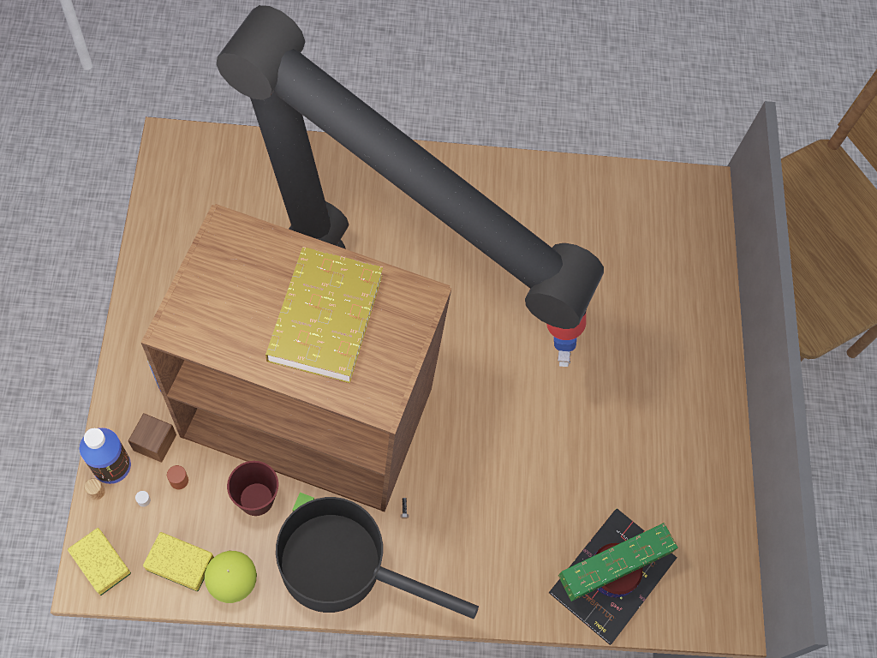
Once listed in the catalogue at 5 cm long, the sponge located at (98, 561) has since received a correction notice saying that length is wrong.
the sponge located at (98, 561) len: 10 cm
